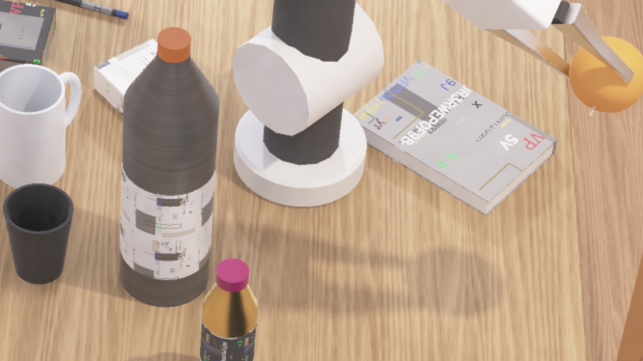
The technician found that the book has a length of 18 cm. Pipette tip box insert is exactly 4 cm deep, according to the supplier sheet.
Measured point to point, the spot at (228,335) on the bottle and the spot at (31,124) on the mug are 33 cm apart.
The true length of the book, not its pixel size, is 18 cm.
